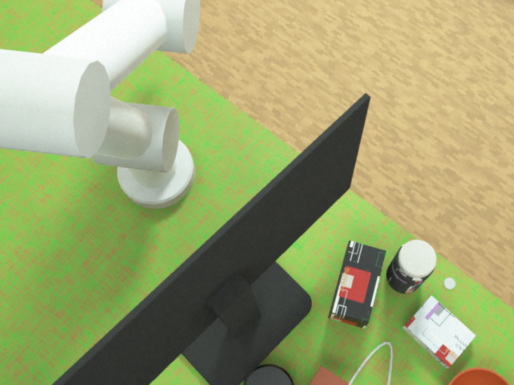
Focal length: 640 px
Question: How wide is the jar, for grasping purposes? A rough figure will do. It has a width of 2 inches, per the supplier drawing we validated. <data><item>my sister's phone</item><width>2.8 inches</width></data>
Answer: 2 inches

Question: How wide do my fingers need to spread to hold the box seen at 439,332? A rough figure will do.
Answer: 3 inches

